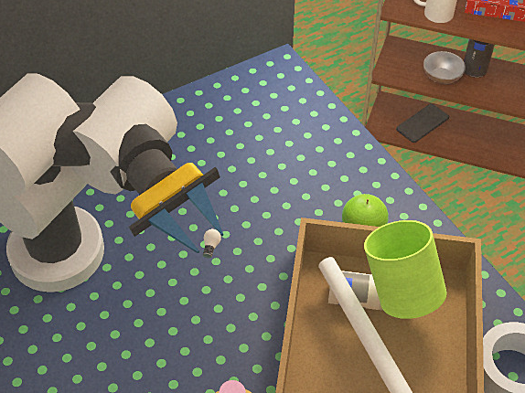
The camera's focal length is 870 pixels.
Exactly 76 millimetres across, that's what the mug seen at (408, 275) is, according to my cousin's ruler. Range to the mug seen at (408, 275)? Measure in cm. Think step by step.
Physical size ≈ 7.6 cm (your figure)
Edges: (373, 277), (438, 261)
Size in pixels = sqrt((438 - 373)^2 + (277 - 261)^2) = 67 px
Depth = focal length * physical size / size in pixels = 870 * 7.6 / 67 = 98.7 cm
